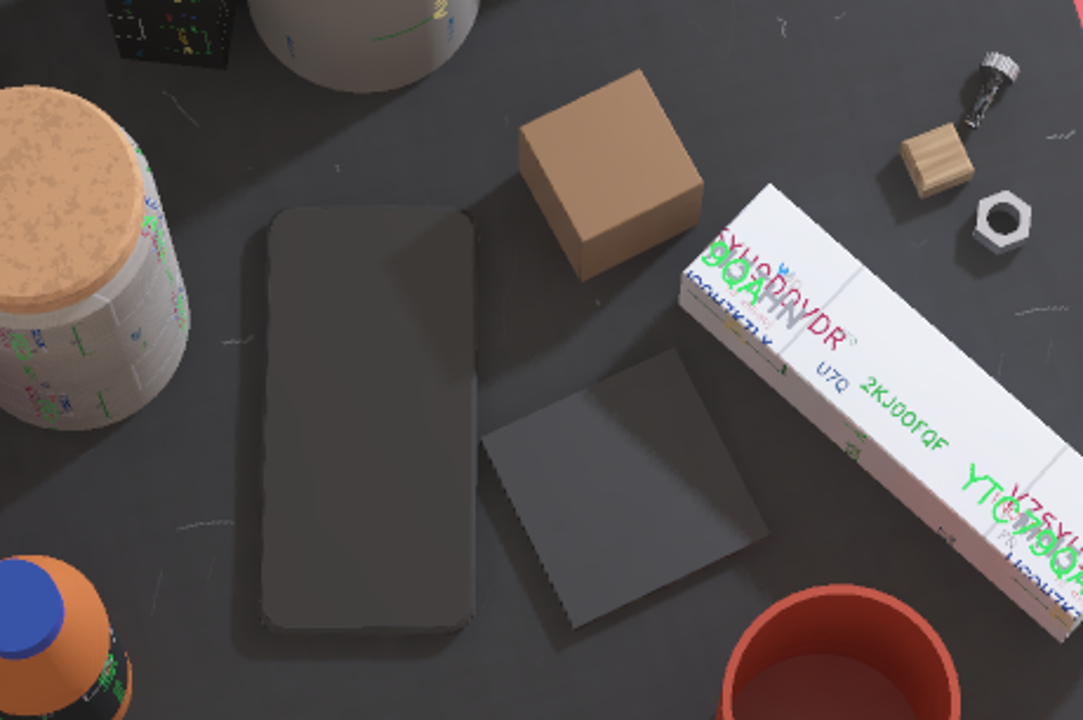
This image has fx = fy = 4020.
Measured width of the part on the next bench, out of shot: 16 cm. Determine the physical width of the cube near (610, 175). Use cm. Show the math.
Distance from the camera: about 143.1 cm
Edges: (542, 209), (679, 140)
Span in the image = sqrt((679 - 542)^2 + (209 - 140)^2) = 153 px
True span = distance from the camera * span in the image / focal length = 143.1 * 153 / 4020 = 5.4 cm
